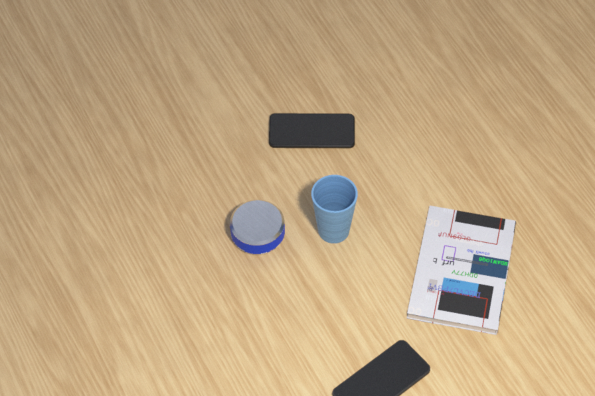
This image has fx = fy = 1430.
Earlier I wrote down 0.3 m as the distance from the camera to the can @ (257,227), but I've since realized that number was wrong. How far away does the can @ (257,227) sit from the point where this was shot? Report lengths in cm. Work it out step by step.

Actual span ≈ 8.3 cm
Edge pixels: (230, 227), (284, 227)
Span in the image = 284 − 230 = 54 px
Distance from the camera = focal length × actual span / span in the image = 1430 × 8.3 / 54 = 219.8 cm
